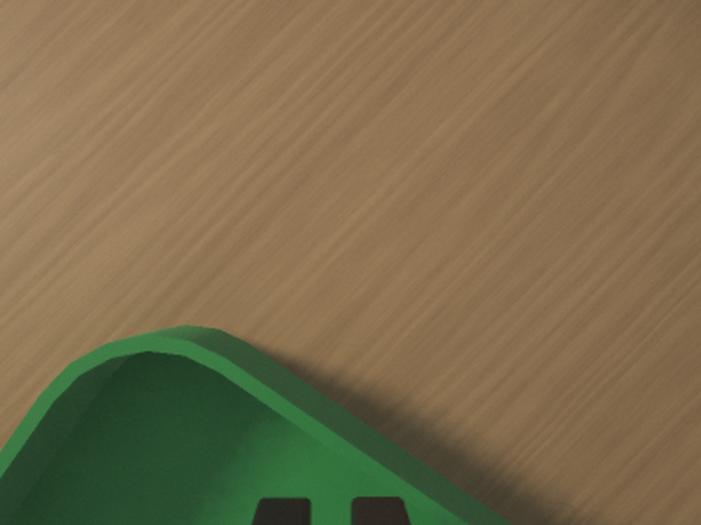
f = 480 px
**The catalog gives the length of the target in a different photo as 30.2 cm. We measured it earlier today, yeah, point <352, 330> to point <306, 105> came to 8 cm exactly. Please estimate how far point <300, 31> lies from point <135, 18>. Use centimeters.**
5.8

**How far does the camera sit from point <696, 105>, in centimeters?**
17.4

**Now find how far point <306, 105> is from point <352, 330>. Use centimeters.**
8

